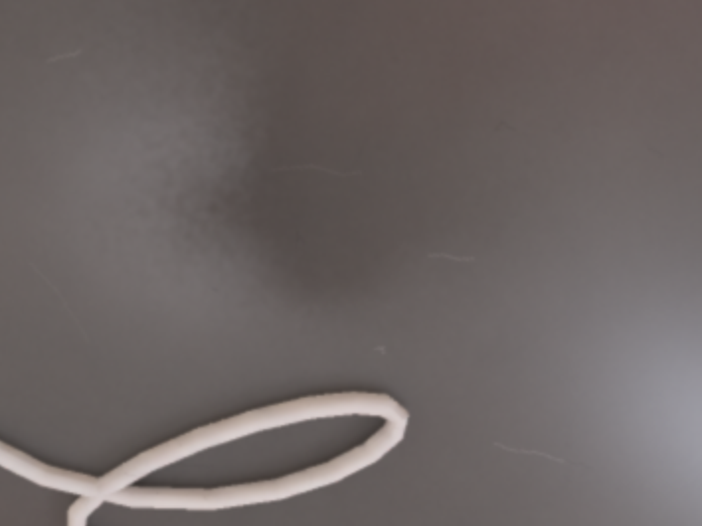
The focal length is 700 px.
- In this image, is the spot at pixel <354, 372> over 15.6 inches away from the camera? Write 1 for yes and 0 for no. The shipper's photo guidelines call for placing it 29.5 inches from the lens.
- 0
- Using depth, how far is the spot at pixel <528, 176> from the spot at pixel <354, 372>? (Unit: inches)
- My estimate is 2.6 inches.
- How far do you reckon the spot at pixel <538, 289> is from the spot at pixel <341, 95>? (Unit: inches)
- Approximately 2.8 inches.
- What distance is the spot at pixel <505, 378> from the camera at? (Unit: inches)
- I'd estimate 7.8 inches.
